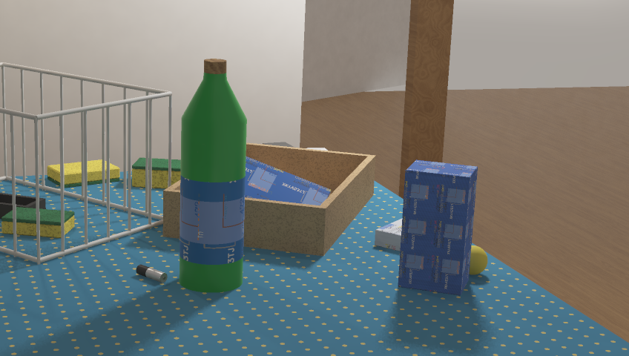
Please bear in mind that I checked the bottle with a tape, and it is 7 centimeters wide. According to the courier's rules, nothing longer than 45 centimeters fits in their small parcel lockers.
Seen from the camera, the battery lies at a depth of 125 centimeters.
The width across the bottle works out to 7 centimeters.
